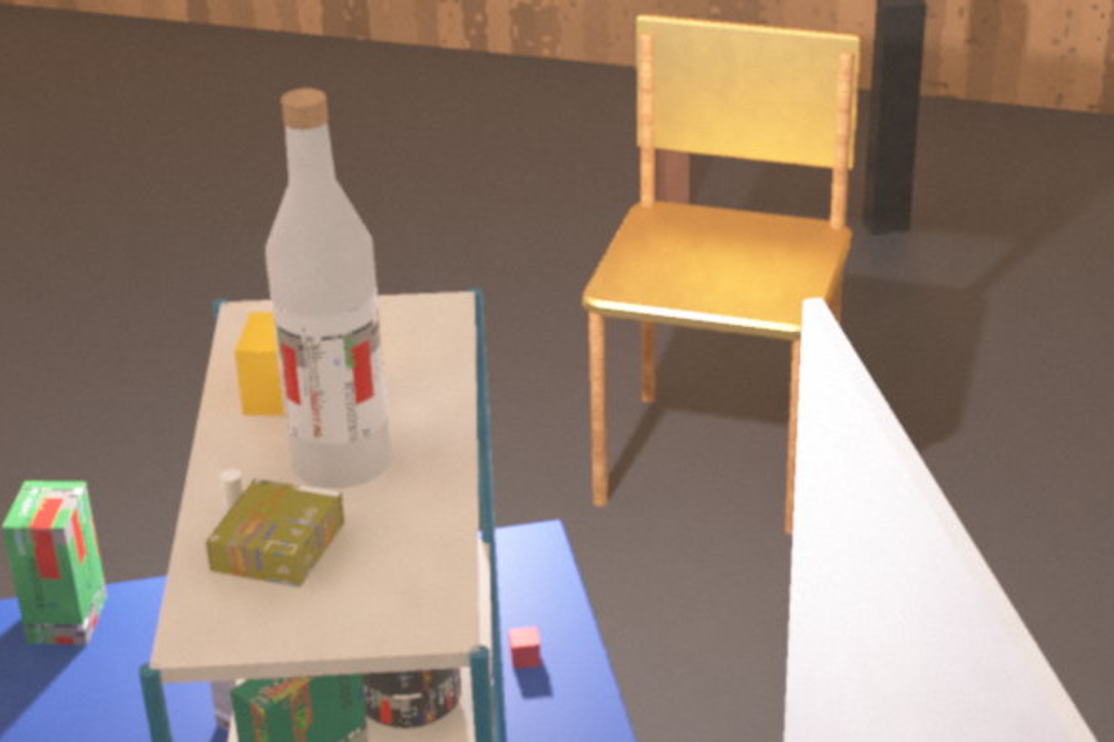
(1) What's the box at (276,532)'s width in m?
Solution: About 0.08 metres.
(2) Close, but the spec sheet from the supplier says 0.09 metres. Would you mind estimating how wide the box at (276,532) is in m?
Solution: 0.09 metres.
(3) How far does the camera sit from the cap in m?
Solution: About 1.7 metres.
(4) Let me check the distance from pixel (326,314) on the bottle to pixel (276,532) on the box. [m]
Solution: About 0.18 metres.
